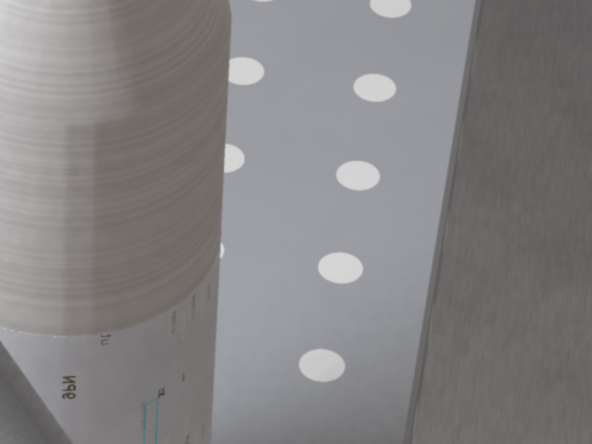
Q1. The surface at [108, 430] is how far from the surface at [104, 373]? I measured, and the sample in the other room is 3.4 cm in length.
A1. 2.3 cm.

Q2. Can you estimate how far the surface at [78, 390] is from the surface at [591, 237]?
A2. 158.4 cm.

